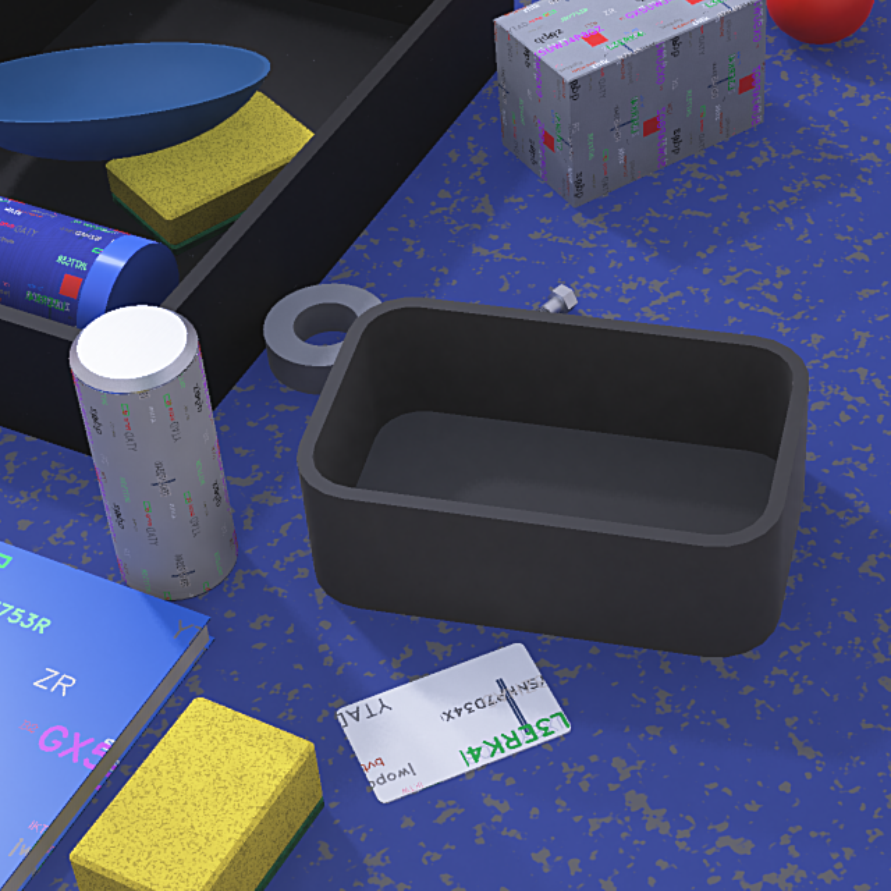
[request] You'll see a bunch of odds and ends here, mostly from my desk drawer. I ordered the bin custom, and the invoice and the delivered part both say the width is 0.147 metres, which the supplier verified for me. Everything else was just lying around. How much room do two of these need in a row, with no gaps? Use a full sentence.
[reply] That would be 0.294 metres.
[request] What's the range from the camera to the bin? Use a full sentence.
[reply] The bin is at a depth of 1.087 metres.
